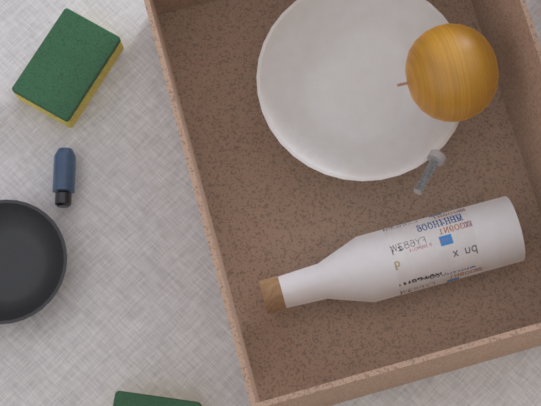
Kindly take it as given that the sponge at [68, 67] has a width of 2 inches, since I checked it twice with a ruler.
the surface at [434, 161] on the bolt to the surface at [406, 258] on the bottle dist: 2.7 inches
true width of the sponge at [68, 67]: 2 inches
